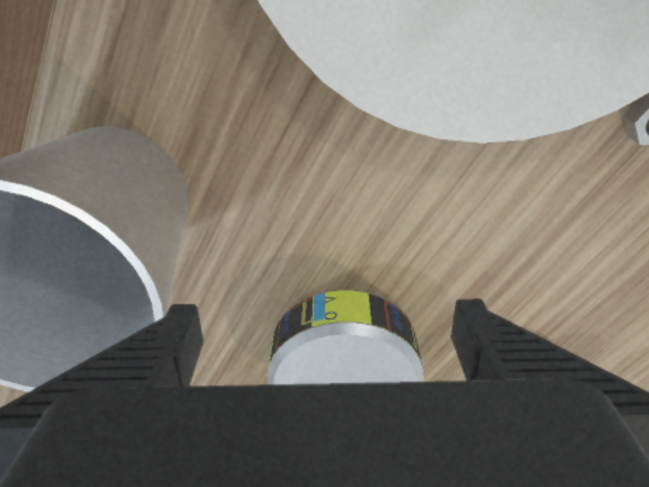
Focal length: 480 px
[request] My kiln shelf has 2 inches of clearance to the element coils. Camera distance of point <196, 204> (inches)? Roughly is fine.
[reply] 9 inches
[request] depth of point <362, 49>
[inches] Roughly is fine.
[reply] 7 inches
